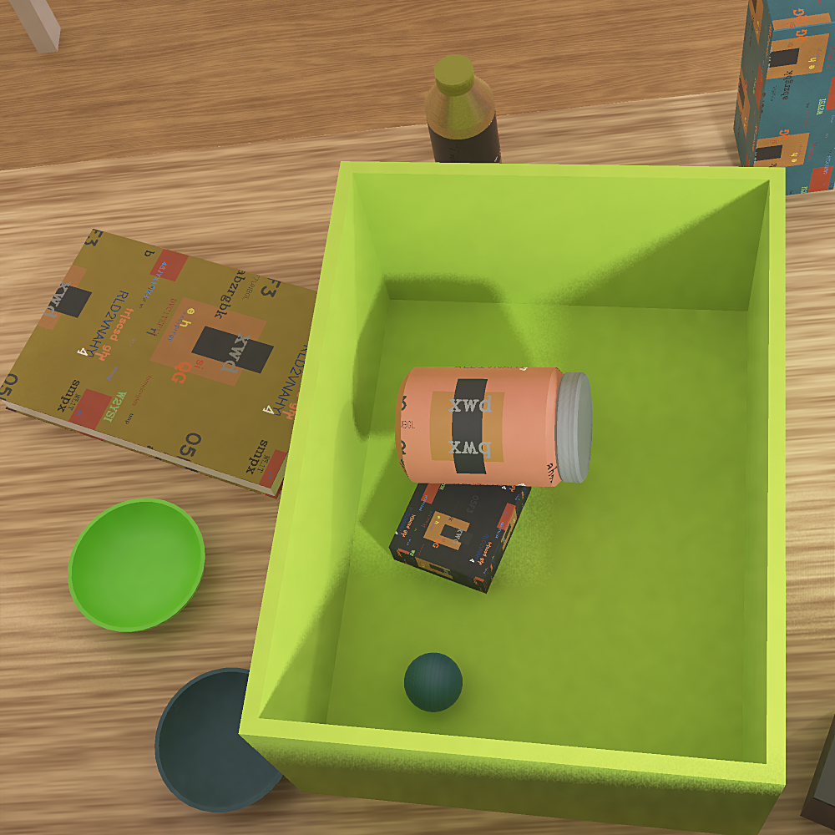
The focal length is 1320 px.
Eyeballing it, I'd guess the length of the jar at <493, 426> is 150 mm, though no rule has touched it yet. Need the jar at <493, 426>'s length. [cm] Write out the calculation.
Distance: about 89.2 cm
Opposite edges: (395, 424), (591, 427)
Apparent size = sqrt((591 - 395)^2 + (427 - 424)^2) = 196 px
Actual size = distance * apparent size / focal length = 89.2 * 196 / 1320 = 13.2 cm
